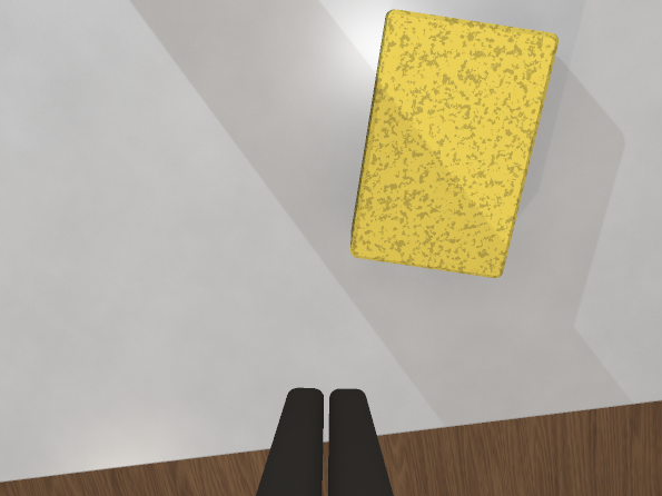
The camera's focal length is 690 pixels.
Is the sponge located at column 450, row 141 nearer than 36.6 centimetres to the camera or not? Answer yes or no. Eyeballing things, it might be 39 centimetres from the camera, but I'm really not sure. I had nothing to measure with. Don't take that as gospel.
Yes.
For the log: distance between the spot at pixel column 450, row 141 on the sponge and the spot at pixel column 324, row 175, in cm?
~7 centimetres.
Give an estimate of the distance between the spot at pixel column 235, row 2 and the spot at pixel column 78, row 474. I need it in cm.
~139.5 centimetres.
